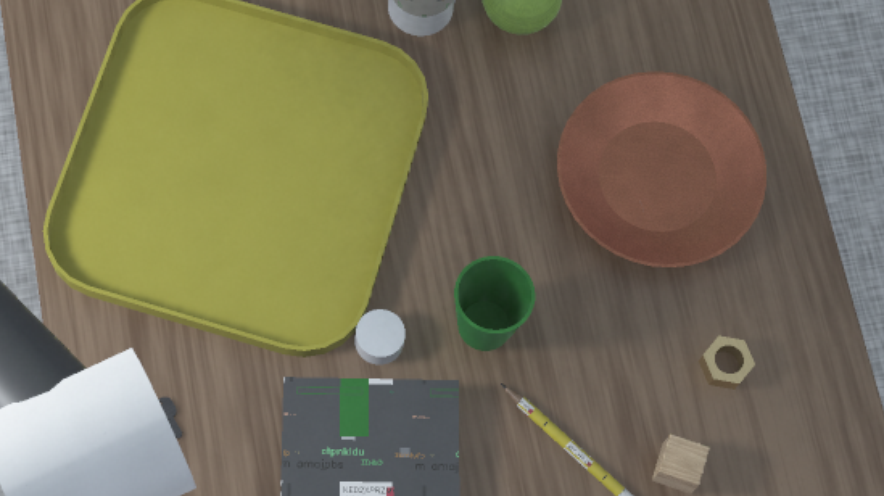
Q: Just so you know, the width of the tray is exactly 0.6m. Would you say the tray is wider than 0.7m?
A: no
